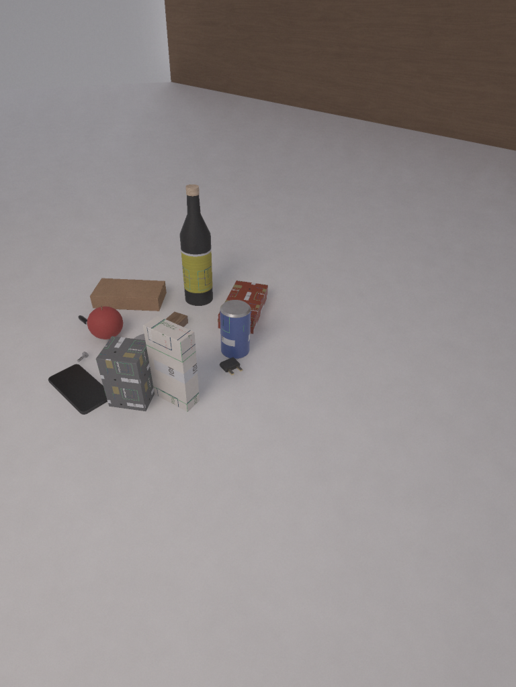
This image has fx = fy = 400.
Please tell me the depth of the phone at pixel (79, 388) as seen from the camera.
806 millimeters from the camera.

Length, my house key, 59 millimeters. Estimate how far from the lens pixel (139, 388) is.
Close to 737 millimeters.

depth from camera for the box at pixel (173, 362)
Depth: 715 millimeters.

